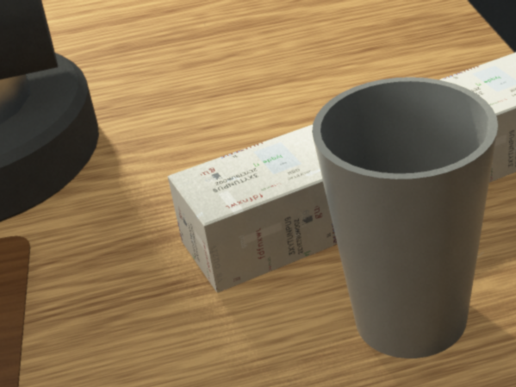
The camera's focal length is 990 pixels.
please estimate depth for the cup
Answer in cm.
Approx. 33.6 cm.
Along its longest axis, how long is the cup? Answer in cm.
Approx. 10.6 cm.
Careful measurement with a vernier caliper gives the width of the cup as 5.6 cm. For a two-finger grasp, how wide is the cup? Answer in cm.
5.6 cm.
